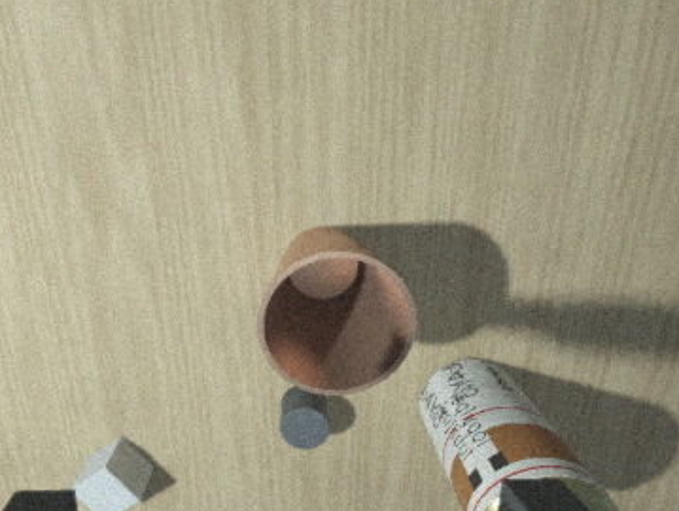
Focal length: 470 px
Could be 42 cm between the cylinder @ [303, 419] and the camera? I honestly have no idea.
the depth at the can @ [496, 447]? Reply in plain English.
25.9 cm or so.

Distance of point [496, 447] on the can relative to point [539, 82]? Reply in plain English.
My estimate is 20.3 cm.

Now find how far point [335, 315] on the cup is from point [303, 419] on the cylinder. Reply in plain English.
About 7.7 cm, straight-line.

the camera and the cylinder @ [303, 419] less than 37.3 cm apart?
yes

